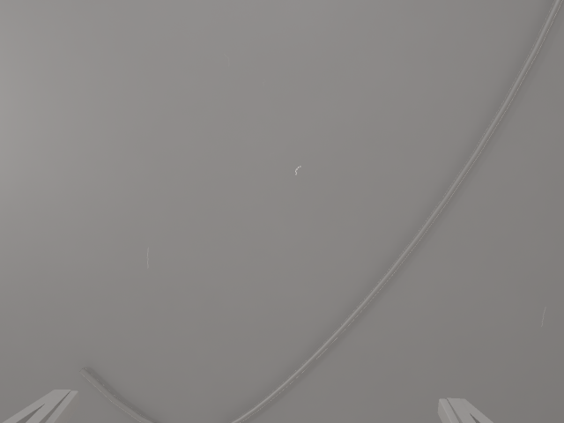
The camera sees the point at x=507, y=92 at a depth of 0.29 meters.
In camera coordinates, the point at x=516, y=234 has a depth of 0.3 meters.
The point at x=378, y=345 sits 0.32 meters from the camera.
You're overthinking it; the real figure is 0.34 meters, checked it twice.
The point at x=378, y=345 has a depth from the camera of 0.34 meters.
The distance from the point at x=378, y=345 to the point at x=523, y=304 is 0.12 meters.
